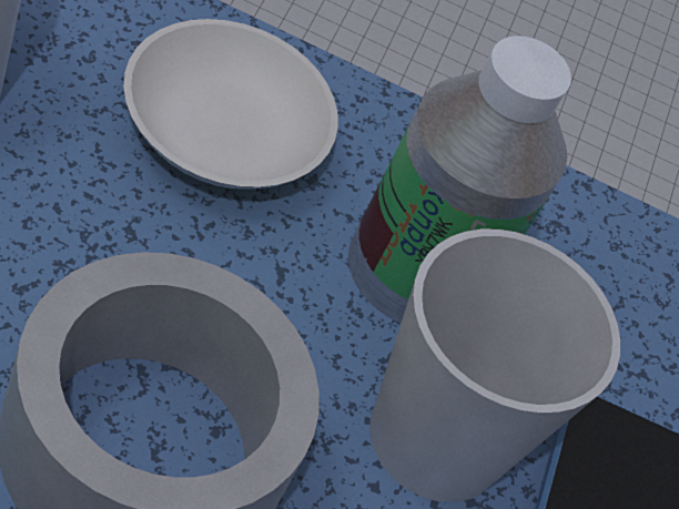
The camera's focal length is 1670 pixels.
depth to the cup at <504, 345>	24.8 inches
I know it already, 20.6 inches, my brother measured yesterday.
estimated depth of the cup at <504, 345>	20.6 inches
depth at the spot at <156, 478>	17.6 inches
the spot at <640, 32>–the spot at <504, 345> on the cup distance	54.6 inches
